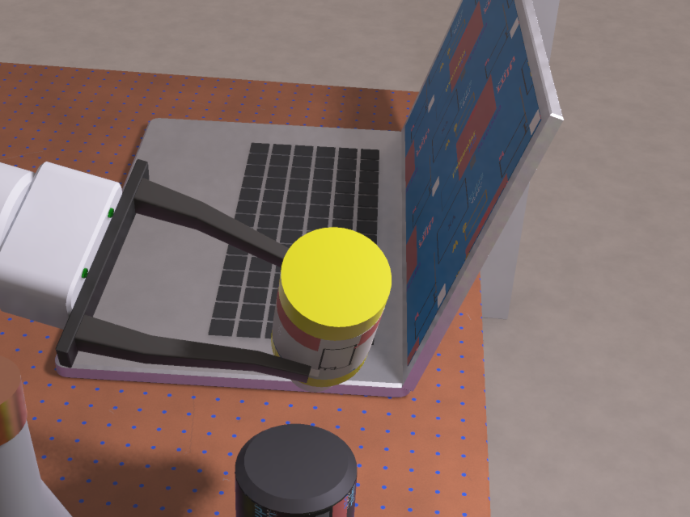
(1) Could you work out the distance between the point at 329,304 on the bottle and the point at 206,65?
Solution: 255.5 cm
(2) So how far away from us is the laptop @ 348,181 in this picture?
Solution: 89.9 cm
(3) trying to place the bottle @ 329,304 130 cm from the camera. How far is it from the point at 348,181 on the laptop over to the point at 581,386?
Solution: 115.4 cm
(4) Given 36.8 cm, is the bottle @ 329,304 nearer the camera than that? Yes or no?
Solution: no
